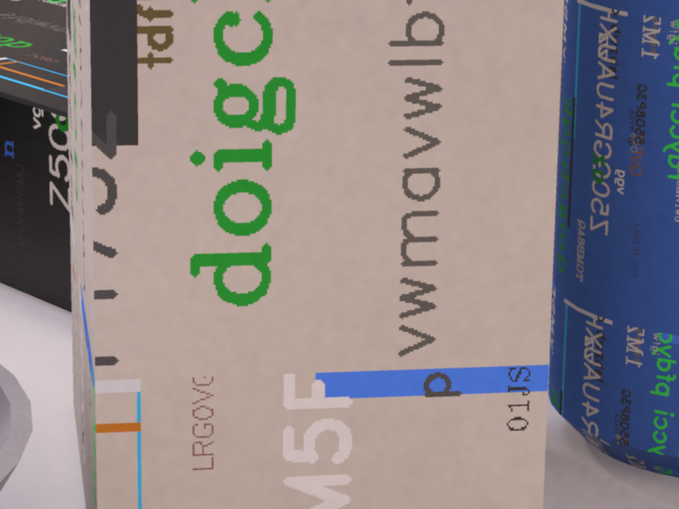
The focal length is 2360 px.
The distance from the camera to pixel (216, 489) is 34 cm.
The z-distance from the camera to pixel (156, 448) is 34 cm.
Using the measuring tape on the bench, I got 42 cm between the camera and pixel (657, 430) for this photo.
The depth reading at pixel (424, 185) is 35 cm.
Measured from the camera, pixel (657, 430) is 42 cm away.
